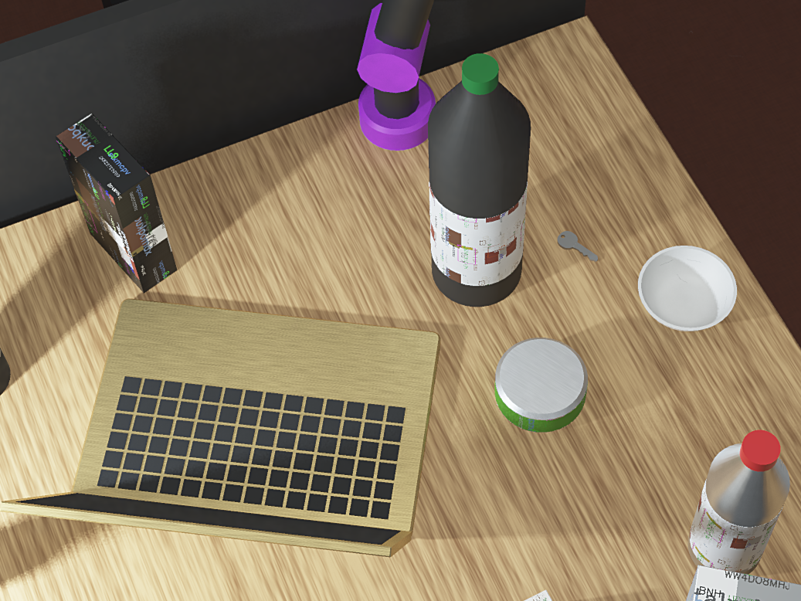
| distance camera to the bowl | 1.59 meters. |
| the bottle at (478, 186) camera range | 1.41 meters. |
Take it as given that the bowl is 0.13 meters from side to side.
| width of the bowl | 0.13 meters. |
